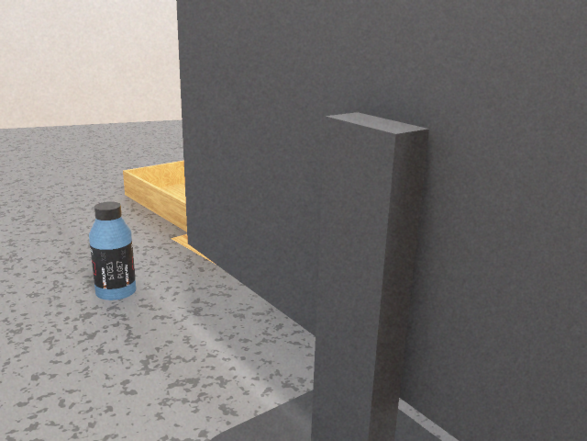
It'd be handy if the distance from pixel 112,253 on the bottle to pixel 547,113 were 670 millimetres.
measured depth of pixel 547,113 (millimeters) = 242
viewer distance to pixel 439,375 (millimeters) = 324
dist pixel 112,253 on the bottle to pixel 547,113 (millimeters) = 533
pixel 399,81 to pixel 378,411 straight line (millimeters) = 197
